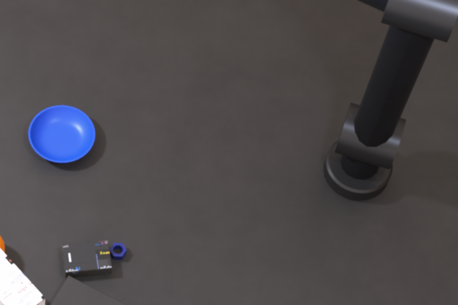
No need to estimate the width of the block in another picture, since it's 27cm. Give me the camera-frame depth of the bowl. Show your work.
Actual span ≈ 11.6 cm
Edges: (28, 134), (94, 134)
Span in pixels = 94 − 28 = 66 px
Focal length ≈ 1500 px
Depth = focal length × actual span / span in pixels = 1500 × 11.6 / 66 = 263.6 cm
